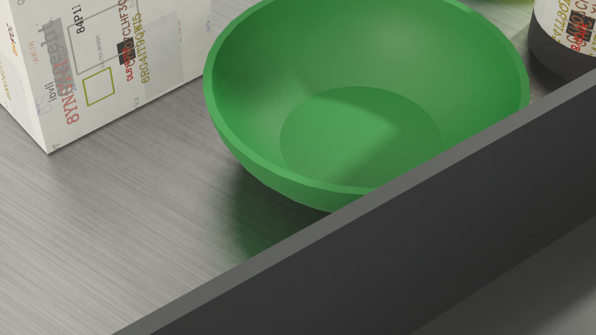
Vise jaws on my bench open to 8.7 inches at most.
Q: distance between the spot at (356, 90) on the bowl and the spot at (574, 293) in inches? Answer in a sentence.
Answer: Measured point to point, the spot at (356, 90) on the bowl and the spot at (574, 293) are 4.6 inches apart.
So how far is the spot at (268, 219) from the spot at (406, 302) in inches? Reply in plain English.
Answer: Straight-line distance, the spot at (268, 219) to the spot at (406, 302): 2.8 inches.
